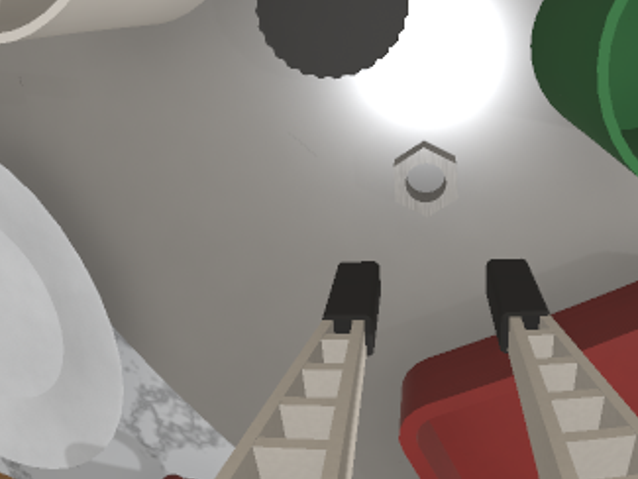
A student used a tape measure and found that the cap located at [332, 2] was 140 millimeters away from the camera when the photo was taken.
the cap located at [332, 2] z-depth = 140 millimeters
